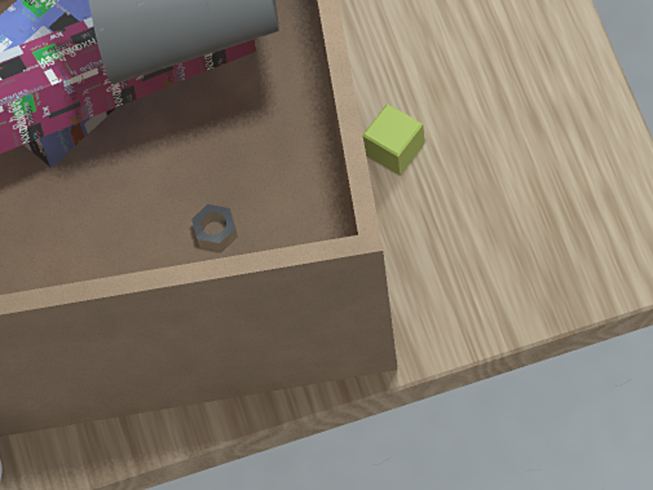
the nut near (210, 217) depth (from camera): 1.55 m
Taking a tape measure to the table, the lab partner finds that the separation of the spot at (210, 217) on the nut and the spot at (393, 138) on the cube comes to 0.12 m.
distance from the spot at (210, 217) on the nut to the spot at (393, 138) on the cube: 0.12 m
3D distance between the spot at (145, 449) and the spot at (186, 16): 0.25 m
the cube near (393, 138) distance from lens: 1.43 m
